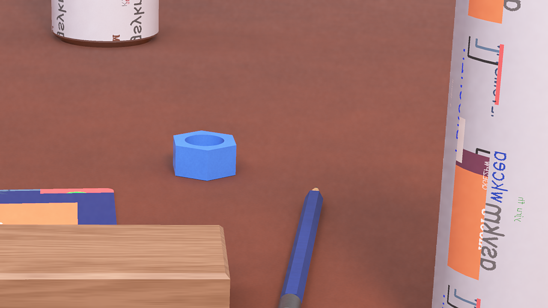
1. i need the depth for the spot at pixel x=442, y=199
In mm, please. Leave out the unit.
378
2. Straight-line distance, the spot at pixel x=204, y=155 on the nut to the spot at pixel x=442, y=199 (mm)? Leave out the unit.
172
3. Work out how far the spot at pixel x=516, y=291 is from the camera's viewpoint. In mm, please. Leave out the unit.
361
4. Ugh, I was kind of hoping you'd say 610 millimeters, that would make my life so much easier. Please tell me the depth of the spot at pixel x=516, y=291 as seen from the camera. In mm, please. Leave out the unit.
361
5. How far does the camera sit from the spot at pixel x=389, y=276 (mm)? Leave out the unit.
440
